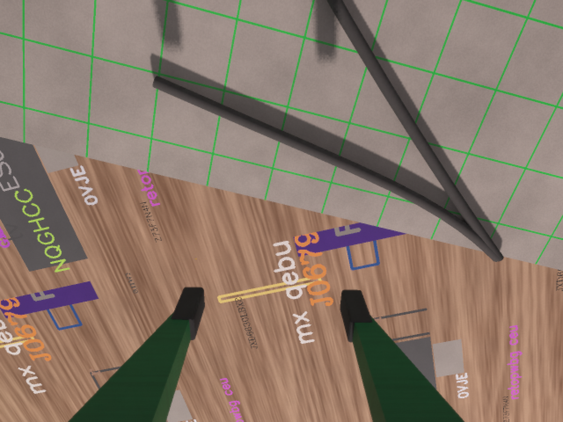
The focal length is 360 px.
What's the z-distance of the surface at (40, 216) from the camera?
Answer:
I'd estimate 21.4 cm.
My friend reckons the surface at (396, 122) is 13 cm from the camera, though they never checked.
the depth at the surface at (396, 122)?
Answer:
Close to 19.1 cm.
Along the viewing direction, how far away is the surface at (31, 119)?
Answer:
Maybe 19.3 cm.
